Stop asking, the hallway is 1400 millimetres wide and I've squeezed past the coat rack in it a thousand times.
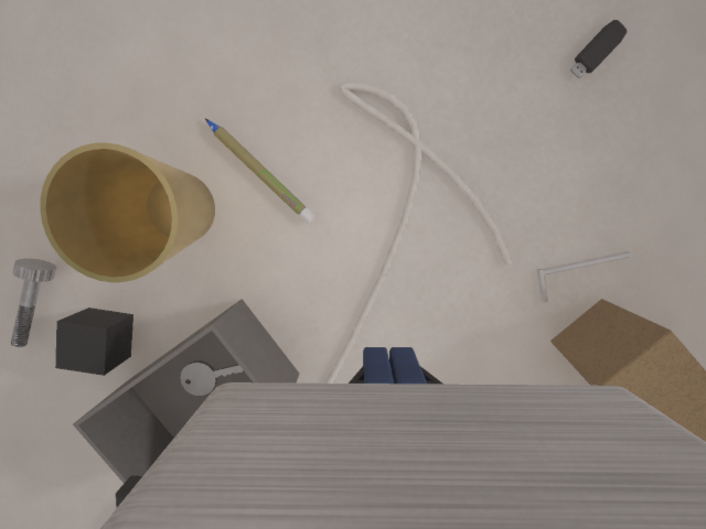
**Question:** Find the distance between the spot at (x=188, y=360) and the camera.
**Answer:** Somewhere near 319 millimetres.

